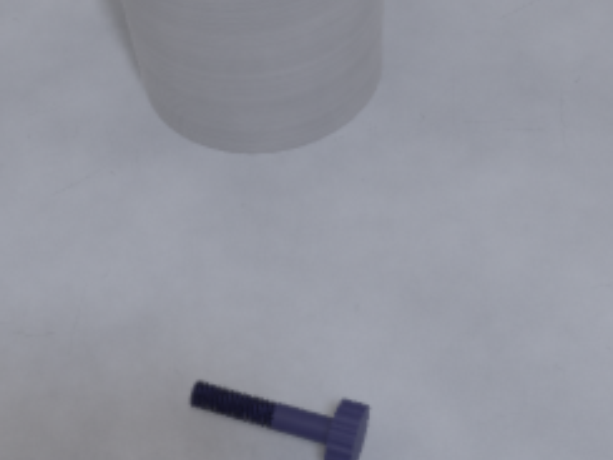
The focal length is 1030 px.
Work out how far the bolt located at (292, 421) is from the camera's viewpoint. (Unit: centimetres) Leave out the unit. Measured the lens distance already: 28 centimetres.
28
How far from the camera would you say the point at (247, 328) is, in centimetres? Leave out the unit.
31
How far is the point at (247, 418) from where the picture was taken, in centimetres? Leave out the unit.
28
